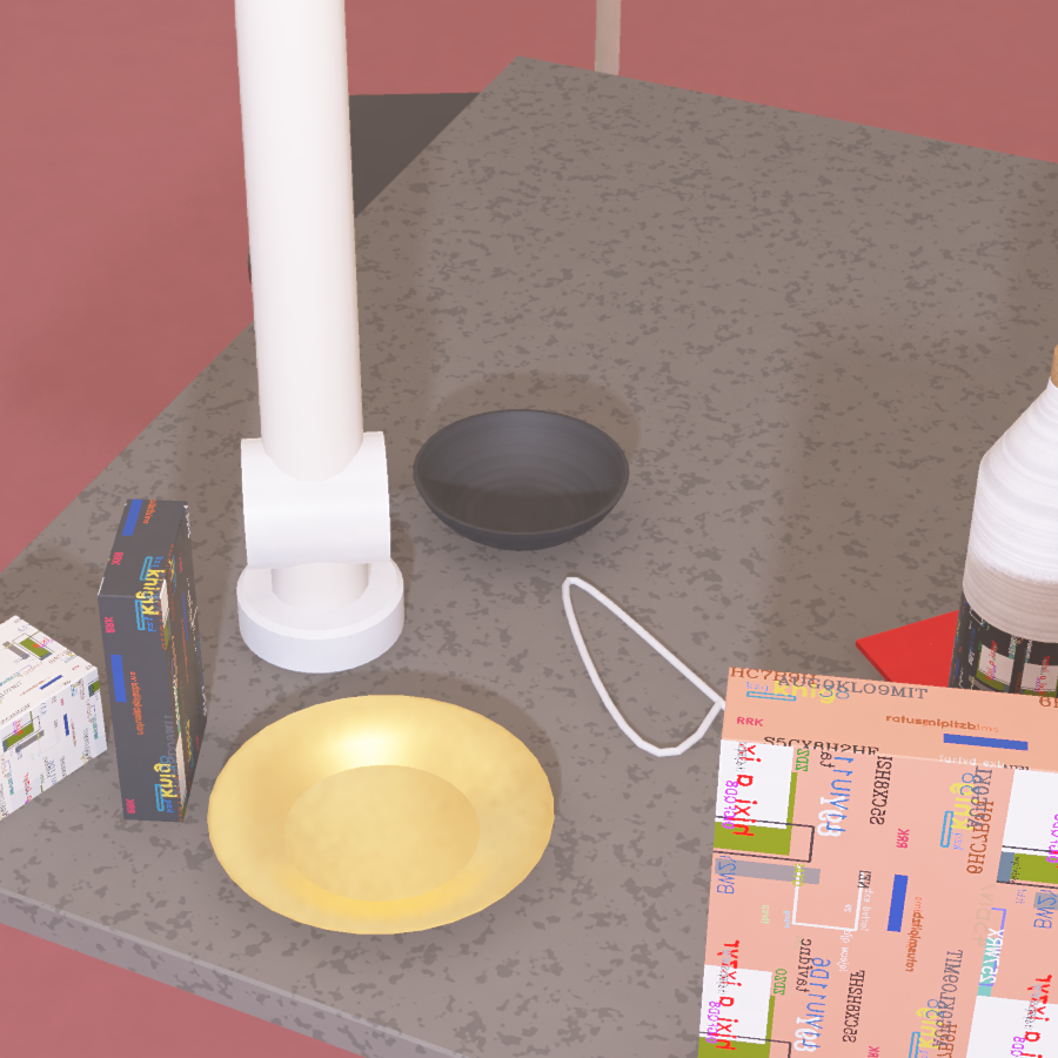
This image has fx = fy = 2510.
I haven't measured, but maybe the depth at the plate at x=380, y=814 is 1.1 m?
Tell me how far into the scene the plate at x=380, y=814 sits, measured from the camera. 1.47 m
